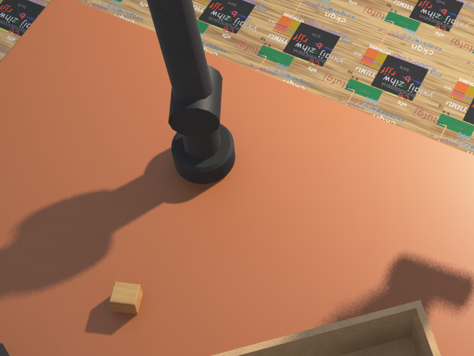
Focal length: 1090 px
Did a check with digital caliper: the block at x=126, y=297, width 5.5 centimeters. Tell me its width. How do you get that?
Physical size = 5.5 cm (your figure)
So the width is 5.5 cm.
